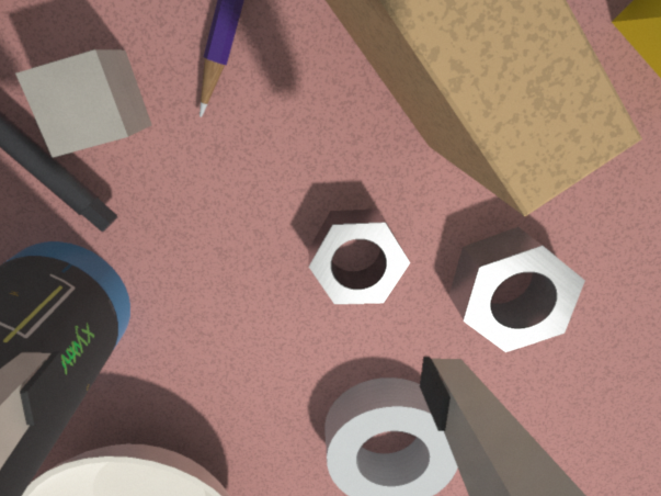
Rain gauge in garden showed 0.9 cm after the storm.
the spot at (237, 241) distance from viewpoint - 19 cm
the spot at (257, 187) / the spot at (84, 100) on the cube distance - 6.6 cm
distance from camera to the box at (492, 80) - 9.3 cm
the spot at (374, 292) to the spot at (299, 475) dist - 11.7 cm
